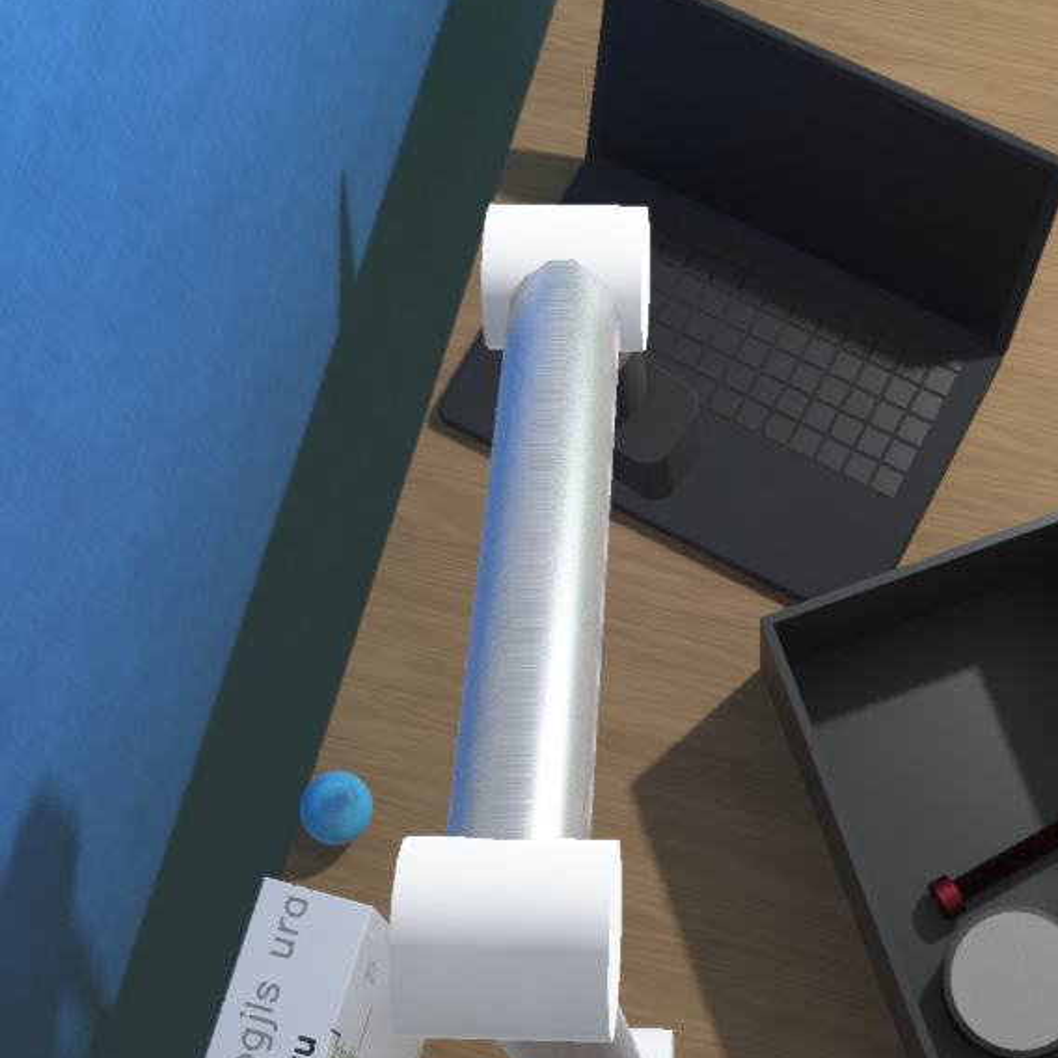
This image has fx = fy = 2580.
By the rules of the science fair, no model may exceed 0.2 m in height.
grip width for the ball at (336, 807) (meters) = 0.04
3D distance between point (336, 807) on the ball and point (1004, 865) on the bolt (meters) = 0.39
